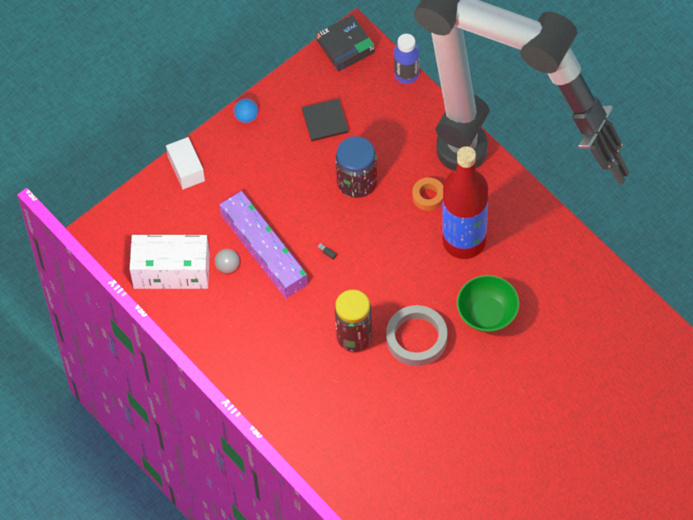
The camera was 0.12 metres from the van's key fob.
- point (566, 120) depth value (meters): 5.66
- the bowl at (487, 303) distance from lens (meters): 4.79
